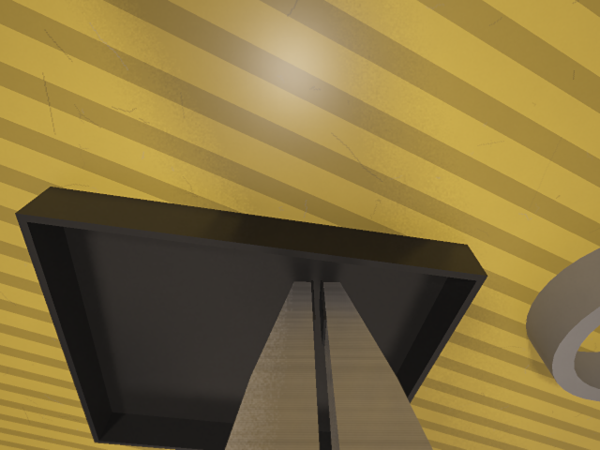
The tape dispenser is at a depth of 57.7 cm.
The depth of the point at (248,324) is 18.6 cm.
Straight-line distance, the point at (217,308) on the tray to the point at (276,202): 6.9 cm.
